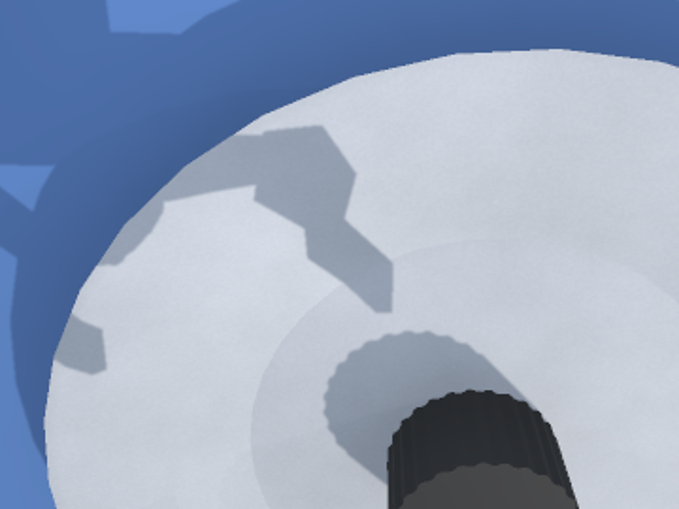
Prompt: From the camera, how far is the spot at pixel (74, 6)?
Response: 16.1 cm.

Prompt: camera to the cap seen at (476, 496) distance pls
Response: 17.6 cm.

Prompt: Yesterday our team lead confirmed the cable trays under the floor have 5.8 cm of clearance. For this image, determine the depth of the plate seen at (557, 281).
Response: 18.1 cm.

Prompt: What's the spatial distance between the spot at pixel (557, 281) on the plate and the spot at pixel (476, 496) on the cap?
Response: 5.4 cm.

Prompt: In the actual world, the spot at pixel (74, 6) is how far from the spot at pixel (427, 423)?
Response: 12.8 cm.

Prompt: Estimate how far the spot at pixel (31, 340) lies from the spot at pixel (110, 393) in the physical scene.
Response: 3.2 cm.

